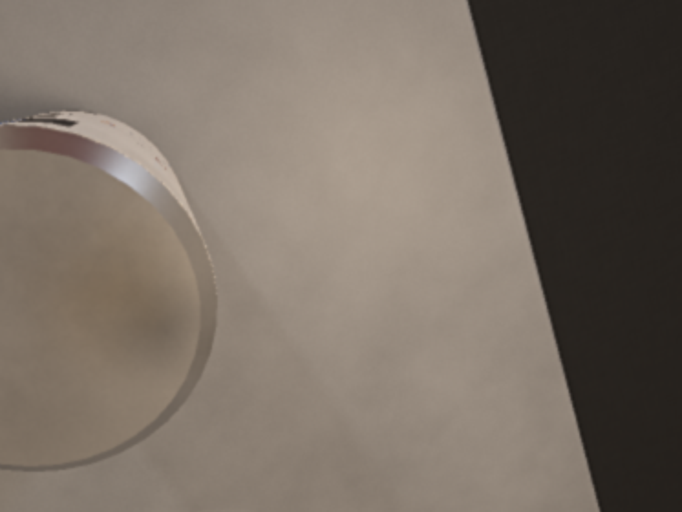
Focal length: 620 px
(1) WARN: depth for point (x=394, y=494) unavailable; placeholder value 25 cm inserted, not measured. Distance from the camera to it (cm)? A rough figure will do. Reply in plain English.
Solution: Point (x=394, y=494) is at a depth of 29 cm.
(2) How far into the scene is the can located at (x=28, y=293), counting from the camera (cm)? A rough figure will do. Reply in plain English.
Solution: The can located at (x=28, y=293) has a depth from the camera of 11 cm.
